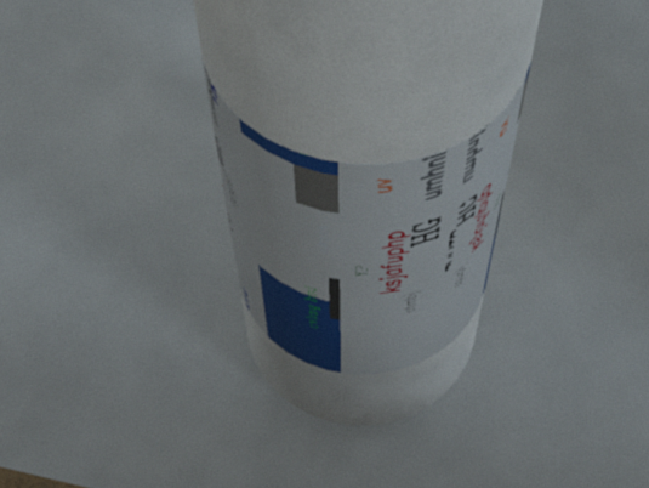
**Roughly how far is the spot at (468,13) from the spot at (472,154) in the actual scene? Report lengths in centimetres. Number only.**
4.9

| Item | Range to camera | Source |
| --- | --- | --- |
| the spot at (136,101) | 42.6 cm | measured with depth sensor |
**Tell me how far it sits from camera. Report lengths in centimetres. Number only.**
42.6

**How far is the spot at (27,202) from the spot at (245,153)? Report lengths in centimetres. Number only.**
16.7

